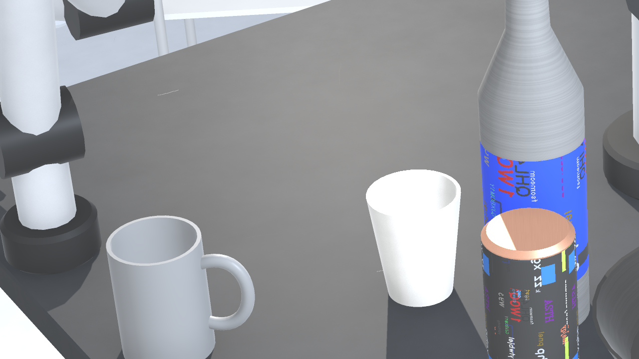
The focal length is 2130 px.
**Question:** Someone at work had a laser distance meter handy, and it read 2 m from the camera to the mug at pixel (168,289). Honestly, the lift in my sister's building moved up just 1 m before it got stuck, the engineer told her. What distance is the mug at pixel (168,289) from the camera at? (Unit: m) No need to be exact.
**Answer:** Depth: 2 m.

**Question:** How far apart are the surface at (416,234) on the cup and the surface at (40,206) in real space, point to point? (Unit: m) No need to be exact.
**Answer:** Straight line: 0.4 m.

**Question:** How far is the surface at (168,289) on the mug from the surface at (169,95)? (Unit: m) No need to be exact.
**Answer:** It comes to 0.6 m.

